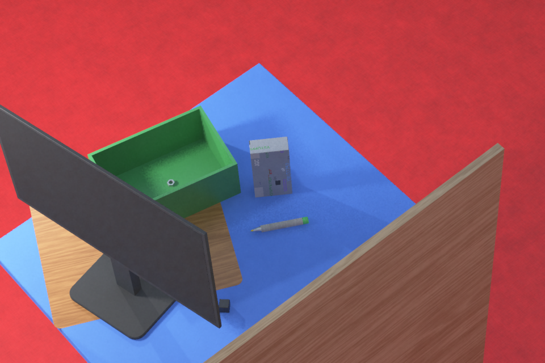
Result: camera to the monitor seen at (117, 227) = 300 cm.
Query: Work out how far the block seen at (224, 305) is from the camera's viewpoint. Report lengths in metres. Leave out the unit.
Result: 3.18
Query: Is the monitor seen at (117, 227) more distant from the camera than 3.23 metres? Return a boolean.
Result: false
